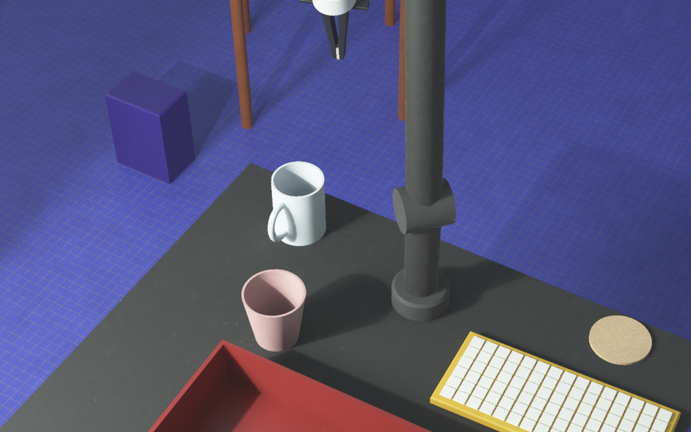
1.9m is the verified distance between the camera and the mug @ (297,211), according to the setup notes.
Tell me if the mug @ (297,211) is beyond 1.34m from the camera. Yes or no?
yes
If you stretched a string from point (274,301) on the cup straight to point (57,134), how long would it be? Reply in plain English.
It comes to 1.49m.
